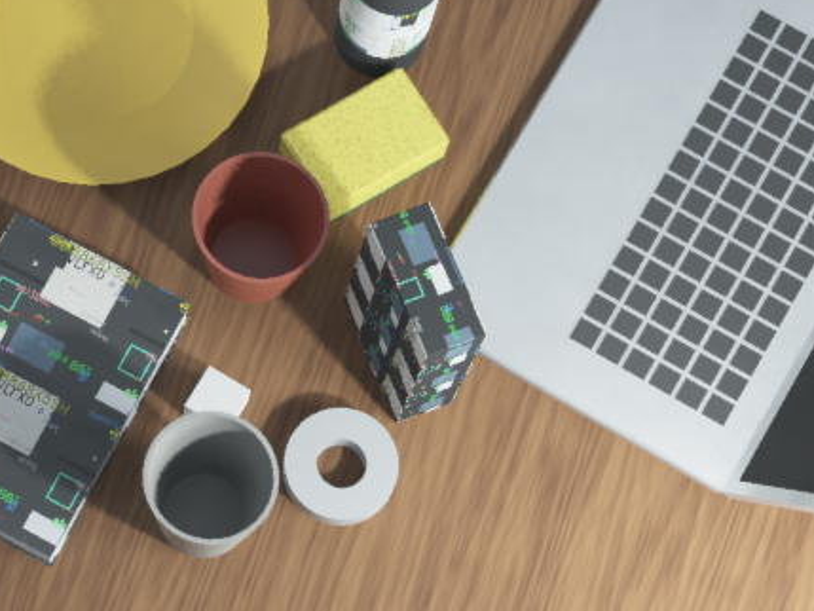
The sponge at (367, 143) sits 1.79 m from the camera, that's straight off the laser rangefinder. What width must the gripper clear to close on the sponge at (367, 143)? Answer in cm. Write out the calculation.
Distance ≈ 179.0 cm (as stated)
Edges: (313, 174), (428, 108)
Span in pixels = √((428 − 313)² + (174 − 108)²) = 133 px
Focal length ≈ 2870 px
Real span = distance × span in pixels ÷ focal length = 179.0 × 133 ÷ 2870 = 8.3 cm
